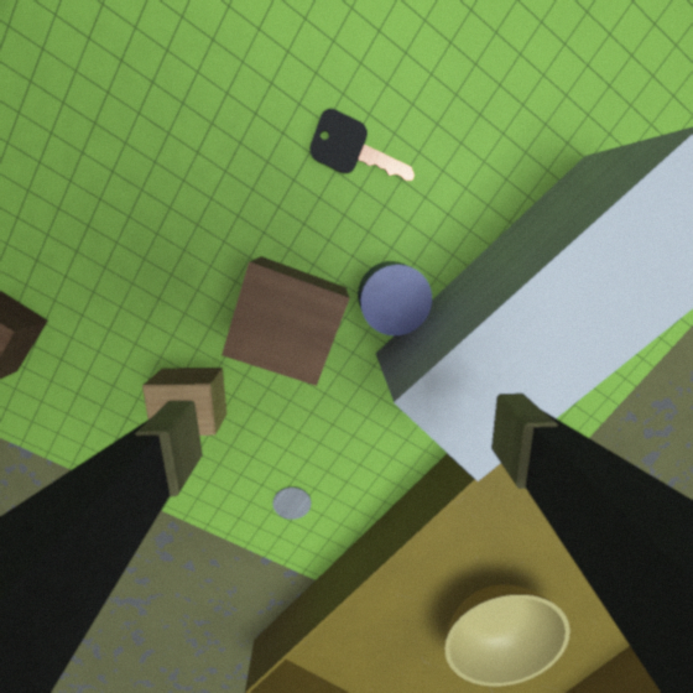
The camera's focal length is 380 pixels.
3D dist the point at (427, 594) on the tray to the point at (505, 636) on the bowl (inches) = 2.8
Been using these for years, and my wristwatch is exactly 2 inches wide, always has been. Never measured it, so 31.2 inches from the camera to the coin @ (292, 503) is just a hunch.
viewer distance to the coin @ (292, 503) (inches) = 9.7
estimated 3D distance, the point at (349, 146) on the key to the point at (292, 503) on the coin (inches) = 8.2
